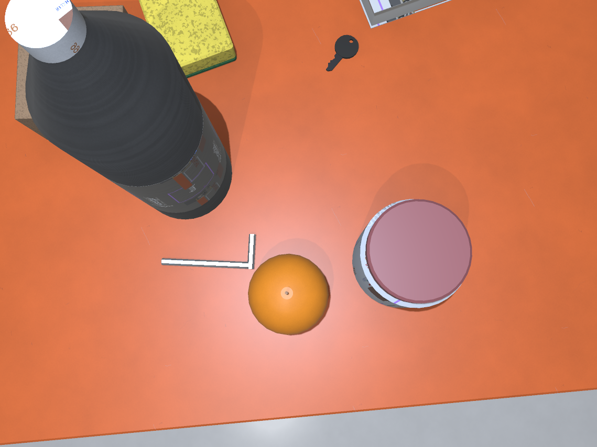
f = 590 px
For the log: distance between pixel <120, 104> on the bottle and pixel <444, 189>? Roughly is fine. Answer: About 34 cm.
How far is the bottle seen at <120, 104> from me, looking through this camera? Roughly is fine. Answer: That's 30 cm.
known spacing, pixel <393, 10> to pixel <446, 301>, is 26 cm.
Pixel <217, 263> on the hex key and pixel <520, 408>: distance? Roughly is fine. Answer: 89 cm
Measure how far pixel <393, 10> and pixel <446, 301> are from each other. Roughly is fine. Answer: 26 cm
